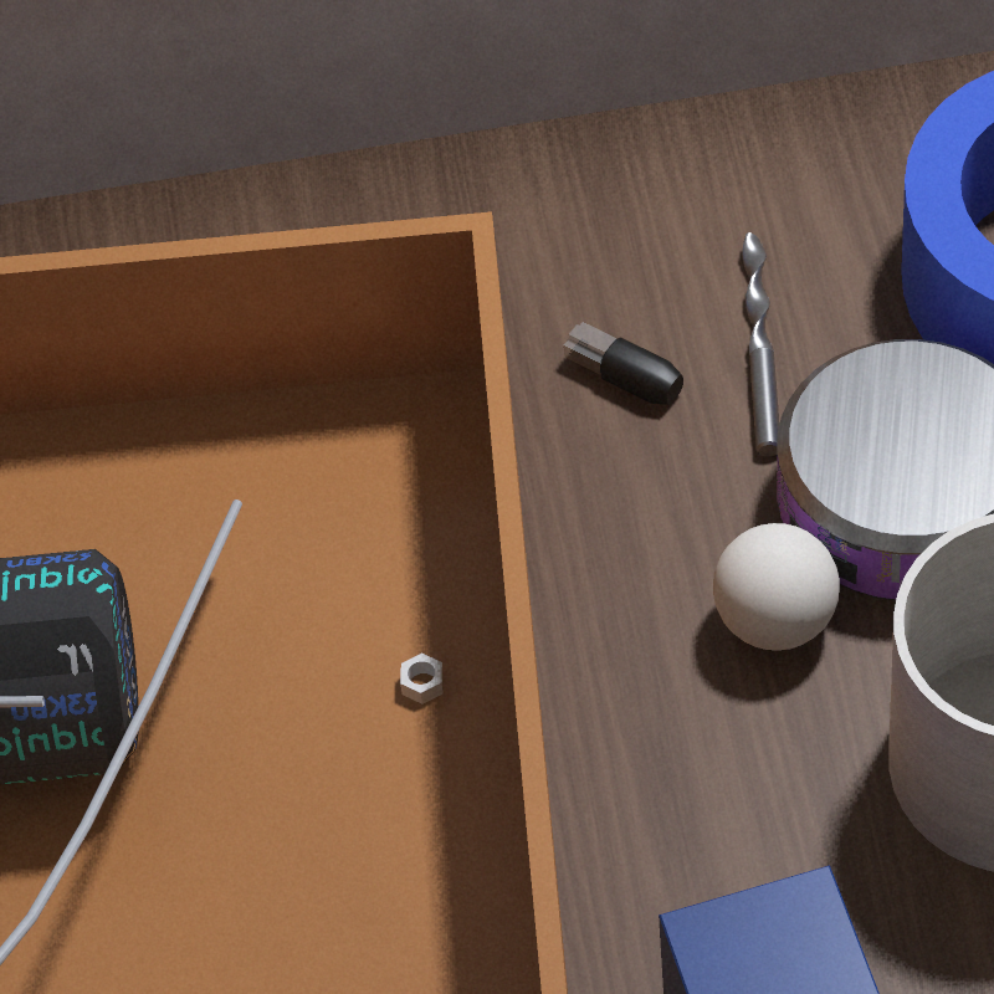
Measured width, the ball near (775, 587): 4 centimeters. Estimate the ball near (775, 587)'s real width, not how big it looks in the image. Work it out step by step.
True span ~ 4.0 cm, as given
No estimate is needed, so the answer is 4.0 cm.
